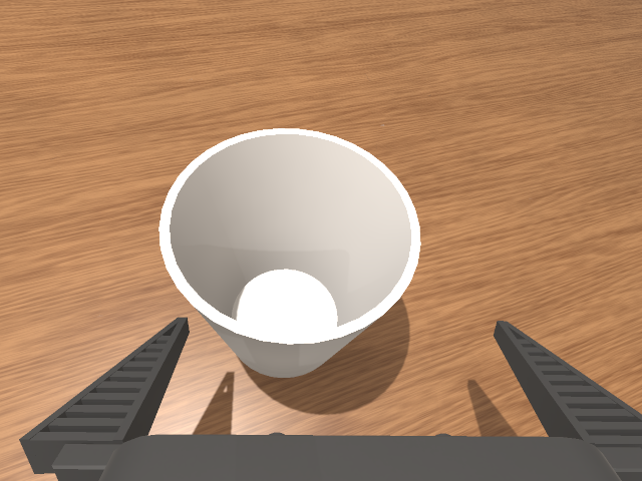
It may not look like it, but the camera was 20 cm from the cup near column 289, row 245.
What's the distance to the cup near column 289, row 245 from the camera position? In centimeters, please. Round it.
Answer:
20
